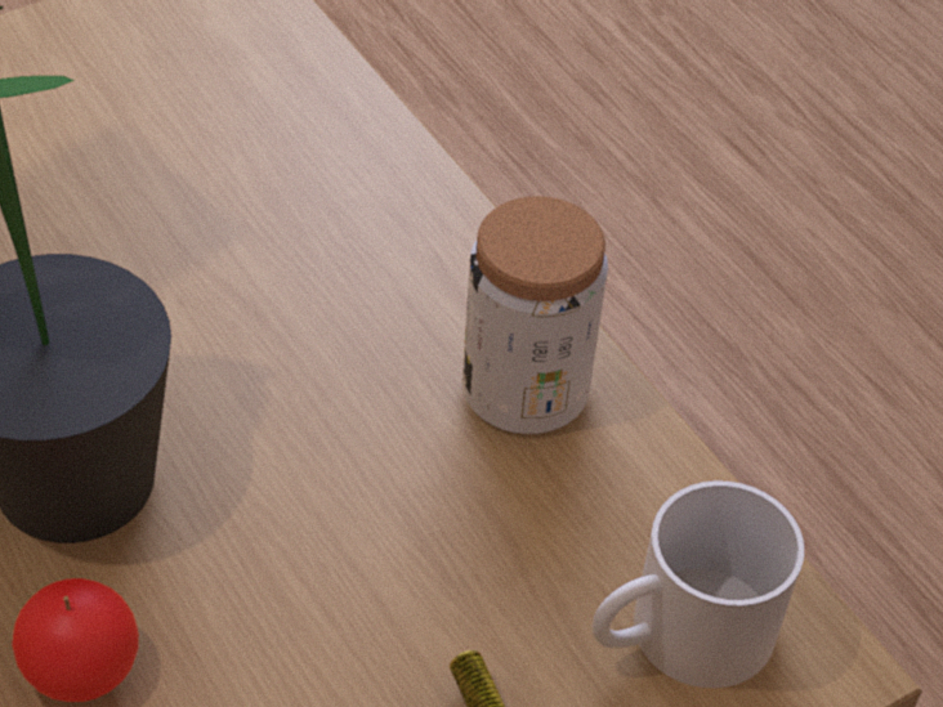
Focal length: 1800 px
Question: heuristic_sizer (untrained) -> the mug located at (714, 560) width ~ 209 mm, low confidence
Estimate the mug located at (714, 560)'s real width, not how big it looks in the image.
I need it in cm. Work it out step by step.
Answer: Depth ≈ 97.0 cm
Edge pixels: (648, 552), (783, 615)
Size in pixels = √((783 - 648)² + (615 - 552)²) = 149 px
Actual size = depth × size in pixels / focal length = 97.0 × 149 / 1800 = 8.0 cm
